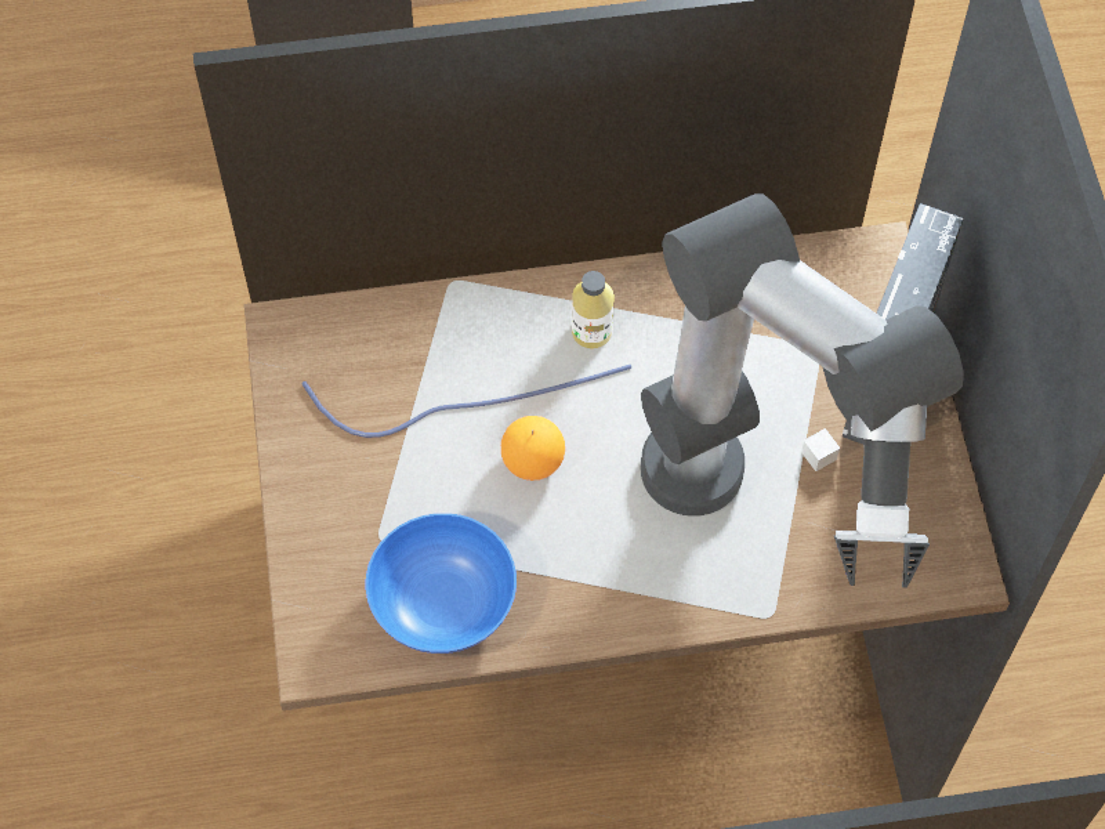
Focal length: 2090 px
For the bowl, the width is 0.6 ft.
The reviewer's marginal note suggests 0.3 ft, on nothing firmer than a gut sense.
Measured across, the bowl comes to 0.6 ft.
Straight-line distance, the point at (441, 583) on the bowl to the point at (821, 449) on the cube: 1.7 ft.
